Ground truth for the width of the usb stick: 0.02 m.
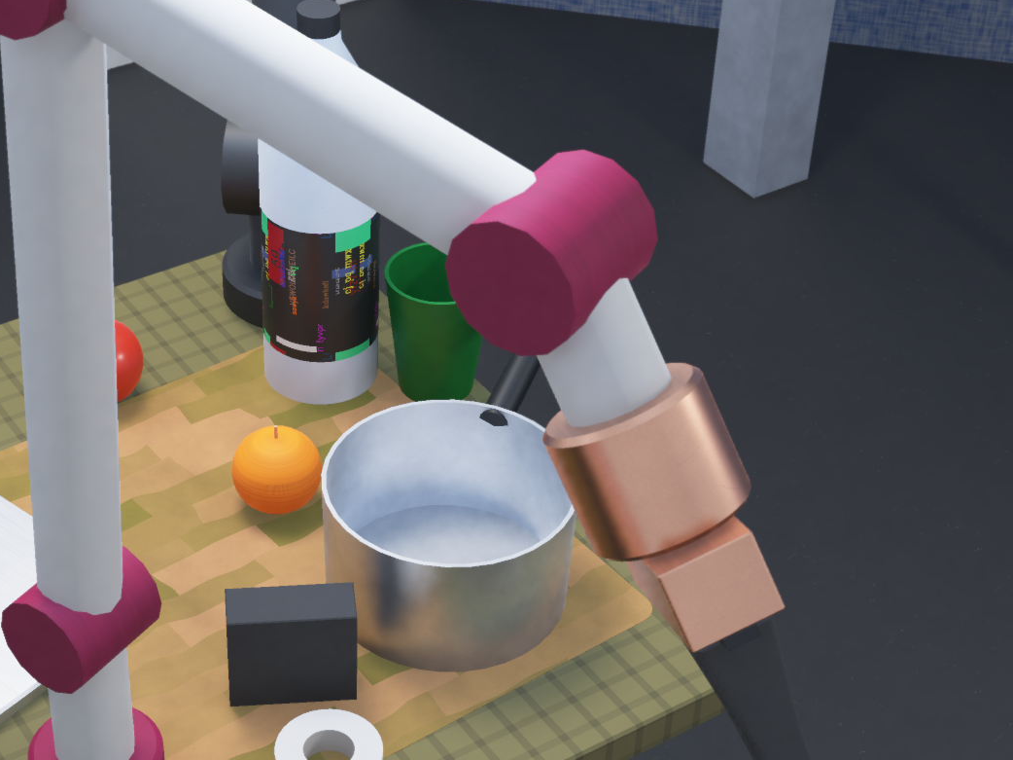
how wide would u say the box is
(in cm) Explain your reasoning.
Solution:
Depth ≈ 132.1 cm
Opposite edges: (227, 647), (355, 641)
Span in the image = √((355 - 227)² + (647 - 641)²) = 128 px
Focal length ≈ 2110 px
Real span = depth · span in the image / focal length = 132.1 · 128 / 2110 = 8.0 cm
